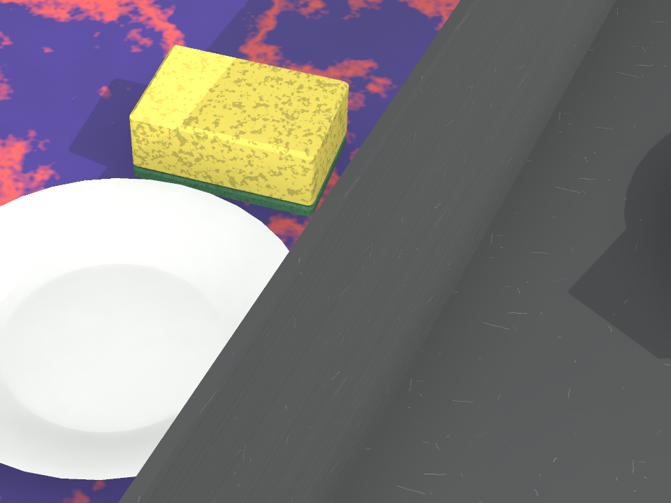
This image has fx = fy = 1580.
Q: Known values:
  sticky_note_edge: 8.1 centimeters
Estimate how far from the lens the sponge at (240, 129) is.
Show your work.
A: Actual size ≈ 9.9 cm
Opposite edges: (136, 105), (341, 152)
Apparent size = √((341 - 136)² + (152 - 105)²) = 210 px
Depth = focal length · actual size / apparent size = 1580 · 9.9 / 210 = 74.5 cm
